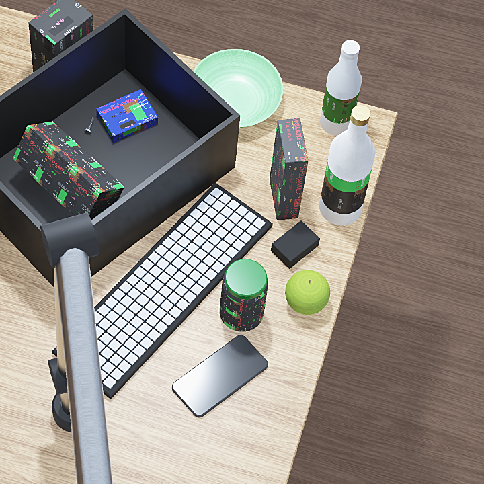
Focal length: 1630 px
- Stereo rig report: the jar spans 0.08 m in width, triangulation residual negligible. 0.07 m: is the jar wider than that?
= yes
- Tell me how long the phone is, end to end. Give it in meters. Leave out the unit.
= 0.17
